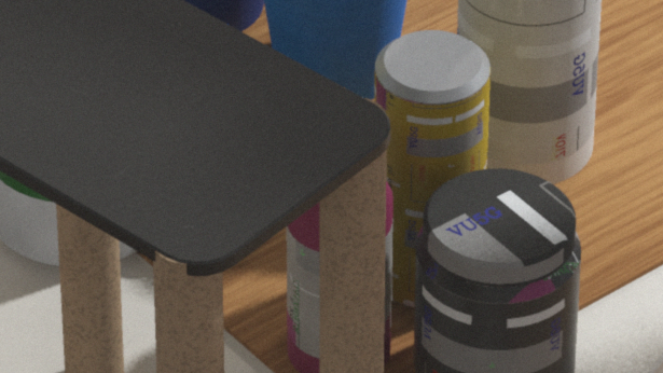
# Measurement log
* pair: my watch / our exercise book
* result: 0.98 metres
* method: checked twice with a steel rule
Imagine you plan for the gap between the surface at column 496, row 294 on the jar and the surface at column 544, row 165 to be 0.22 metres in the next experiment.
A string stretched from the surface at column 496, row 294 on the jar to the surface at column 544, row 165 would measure 0.19 metres.
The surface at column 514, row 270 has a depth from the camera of 1.86 metres.
